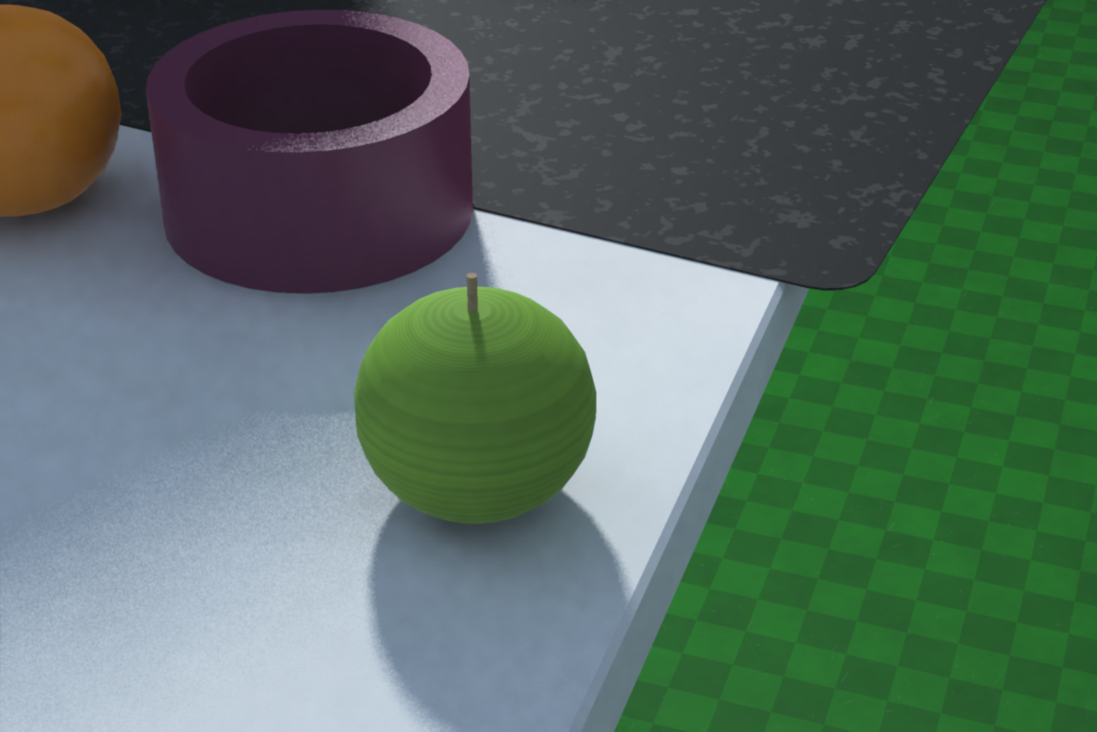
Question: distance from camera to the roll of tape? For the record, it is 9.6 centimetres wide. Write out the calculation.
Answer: Physical size ≈ 9.6 cm (your figure)
Edges: (155, 160), (470, 142)
Size in the image = √((470 - 155)² + (160 - 142)²) = 316 px
Focal length ≈ 1930 px
Distance from the camera = focal length × physical size / size in the image = 1930 × 9.6 / 316 = 58.6 cm
